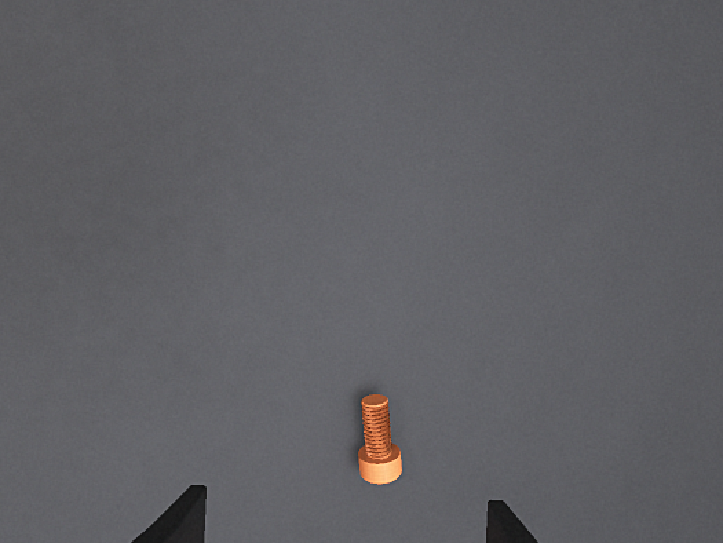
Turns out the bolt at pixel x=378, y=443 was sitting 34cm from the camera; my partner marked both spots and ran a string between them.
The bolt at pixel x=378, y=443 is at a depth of 34cm.
